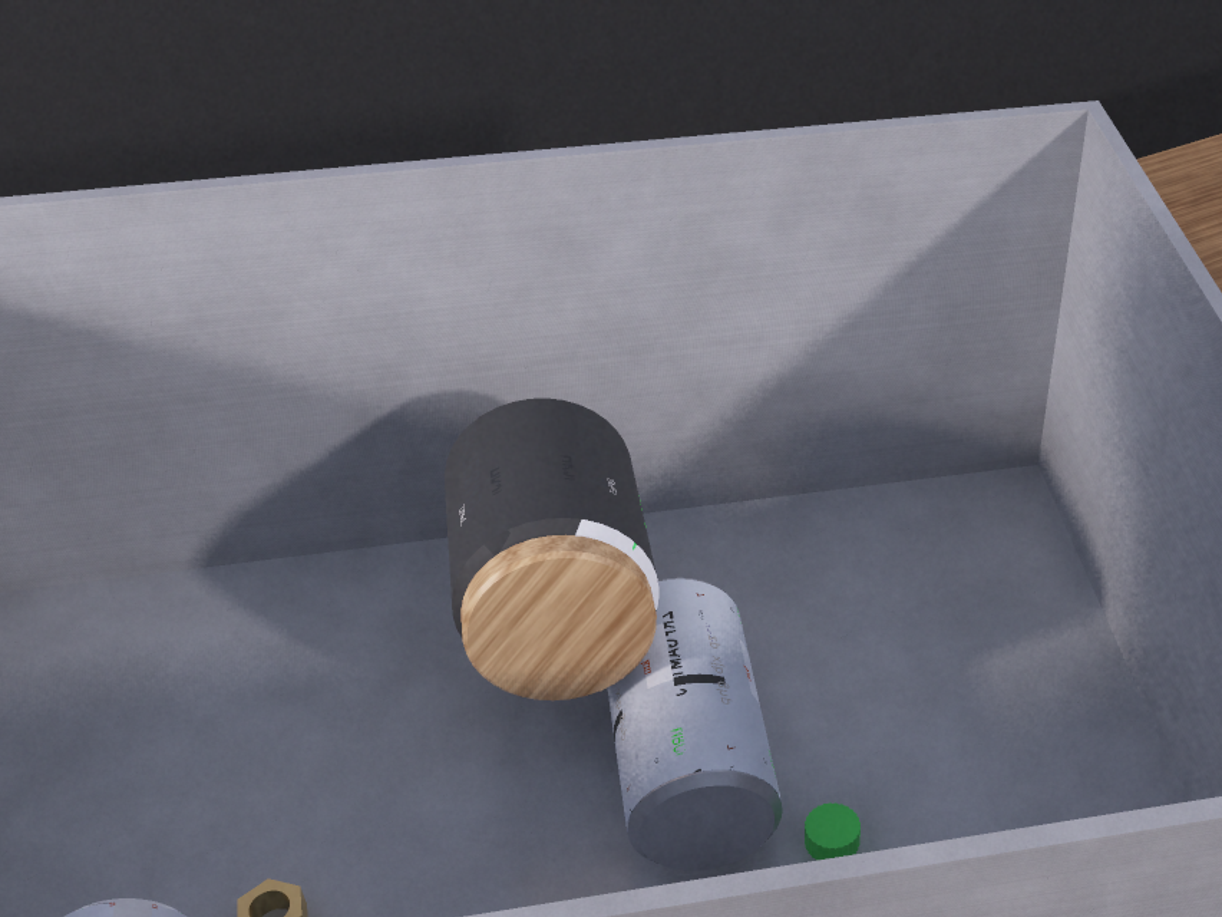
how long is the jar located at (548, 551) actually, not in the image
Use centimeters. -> The span of the jar located at (548, 551) along its longest direction is 13.7 centimeters.
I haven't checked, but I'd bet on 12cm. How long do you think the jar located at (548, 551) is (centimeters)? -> Along its longest axis, the jar located at (548, 551) measures 13.7 centimeters.
